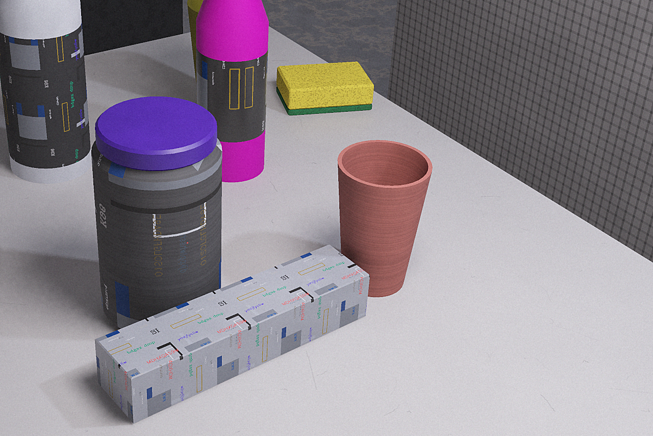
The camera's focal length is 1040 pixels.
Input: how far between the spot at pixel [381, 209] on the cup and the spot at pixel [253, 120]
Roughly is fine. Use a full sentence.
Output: The spot at pixel [381, 209] on the cup and the spot at pixel [253, 120] are 0.2 m apart.
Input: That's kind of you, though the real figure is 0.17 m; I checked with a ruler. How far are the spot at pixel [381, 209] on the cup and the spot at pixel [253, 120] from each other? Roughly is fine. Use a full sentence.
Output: A straight line from the spot at pixel [381, 209] on the cup to the spot at pixel [253, 120] would be 0.17 m long.
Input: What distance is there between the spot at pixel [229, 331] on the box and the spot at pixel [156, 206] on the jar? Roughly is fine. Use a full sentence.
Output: The 3D distance between the spot at pixel [229, 331] on the box and the spot at pixel [156, 206] on the jar comes to 0.08 m.
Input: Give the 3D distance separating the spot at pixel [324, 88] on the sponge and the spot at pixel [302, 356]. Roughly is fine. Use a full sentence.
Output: A string stretched from the spot at pixel [324, 88] on the sponge to the spot at pixel [302, 356] would measure 0.31 m.
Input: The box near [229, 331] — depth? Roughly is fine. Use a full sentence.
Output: The distance between the lens and the box near [229, 331] is 0.58 m.
